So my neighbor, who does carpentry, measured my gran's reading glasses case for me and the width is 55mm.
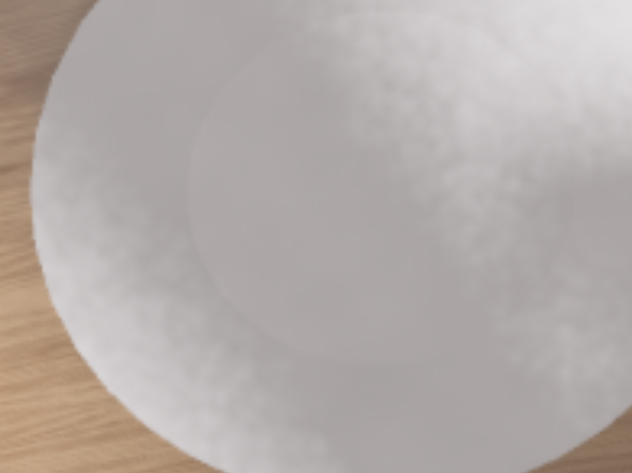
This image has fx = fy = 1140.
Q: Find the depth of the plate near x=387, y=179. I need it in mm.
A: around 387mm
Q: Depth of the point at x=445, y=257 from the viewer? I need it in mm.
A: around 400mm
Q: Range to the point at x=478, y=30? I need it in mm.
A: around 364mm
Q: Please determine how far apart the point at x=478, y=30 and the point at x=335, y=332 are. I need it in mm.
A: around 121mm
